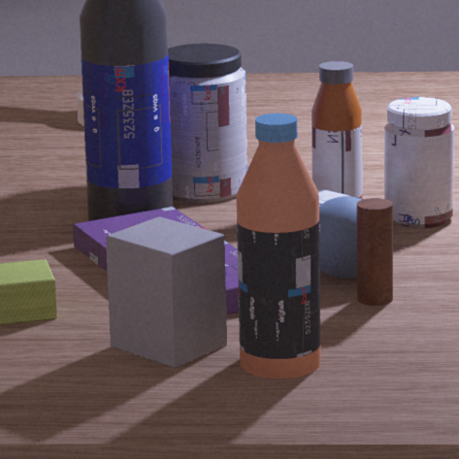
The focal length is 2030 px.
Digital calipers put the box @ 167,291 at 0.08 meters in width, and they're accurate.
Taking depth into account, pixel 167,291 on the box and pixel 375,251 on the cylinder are 0.18 meters apart.
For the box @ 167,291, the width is 0.08 meters.
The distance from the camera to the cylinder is 1.46 meters.
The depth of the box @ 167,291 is 1.35 meters.
